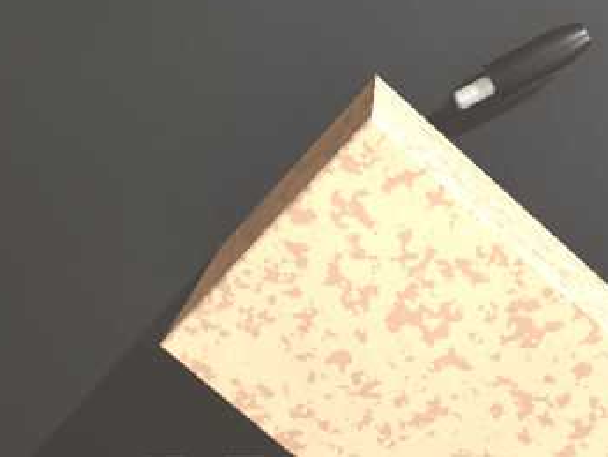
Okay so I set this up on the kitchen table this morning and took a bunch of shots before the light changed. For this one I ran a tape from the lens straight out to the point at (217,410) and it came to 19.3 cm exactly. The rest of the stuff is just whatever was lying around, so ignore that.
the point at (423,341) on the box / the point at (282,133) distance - 6.5 cm
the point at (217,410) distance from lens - 19.3 cm
